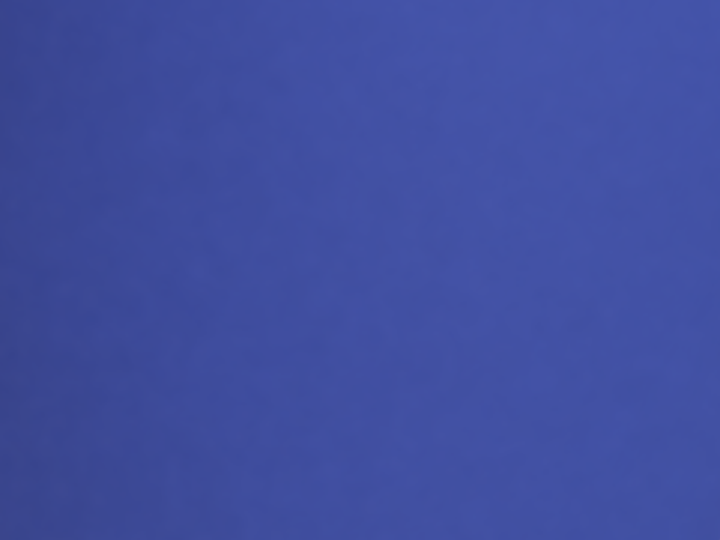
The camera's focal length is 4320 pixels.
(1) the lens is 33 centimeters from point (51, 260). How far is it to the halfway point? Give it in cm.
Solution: 16.5 centimeters
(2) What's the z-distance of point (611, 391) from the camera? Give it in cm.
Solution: 34.2 centimeters
